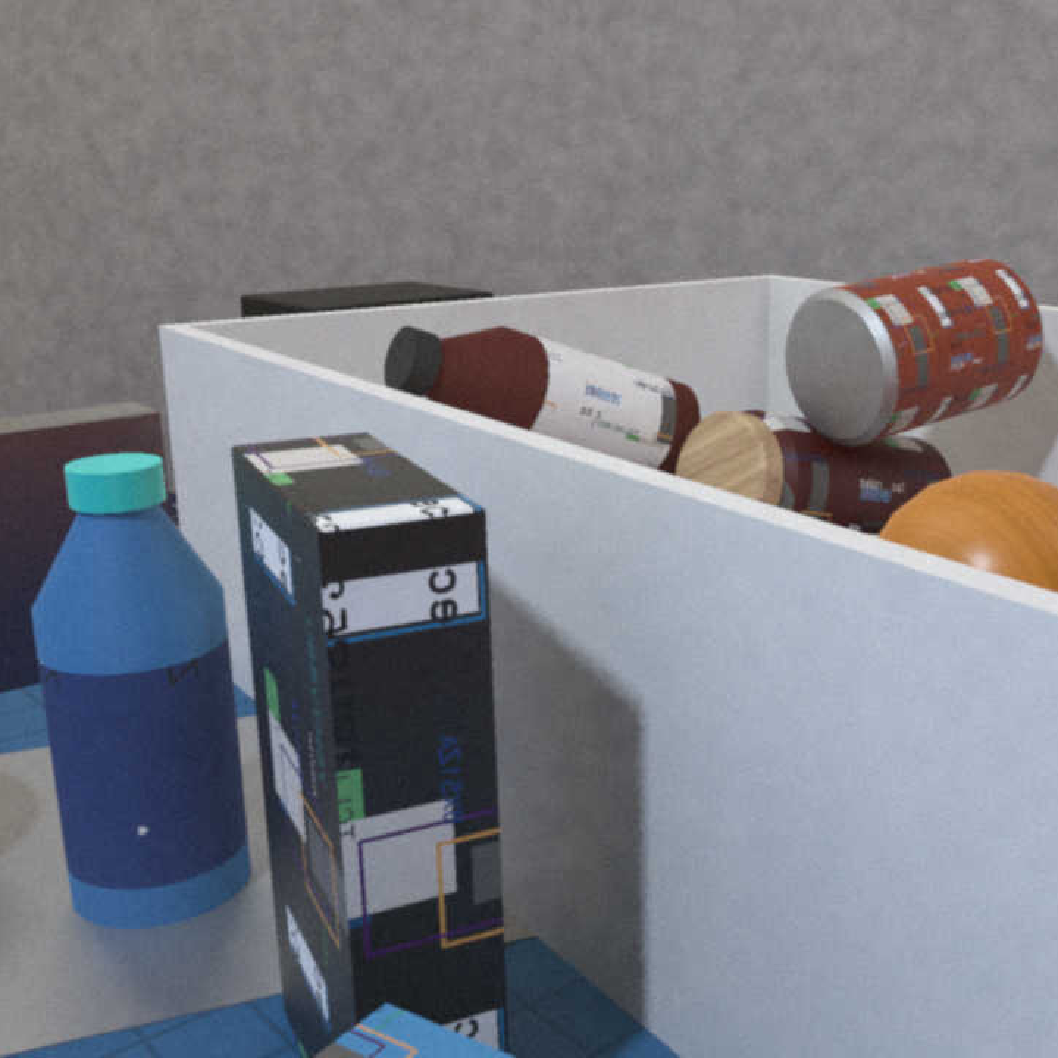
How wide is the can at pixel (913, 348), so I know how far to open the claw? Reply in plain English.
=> Somewhere near 7 centimetres.
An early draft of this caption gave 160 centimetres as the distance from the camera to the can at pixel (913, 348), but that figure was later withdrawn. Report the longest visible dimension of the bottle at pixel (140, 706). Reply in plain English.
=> I'd put the bottle at pixel (140, 706) at 16 centimetres.
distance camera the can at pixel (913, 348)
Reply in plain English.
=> Roughly 61.9 centimetres.
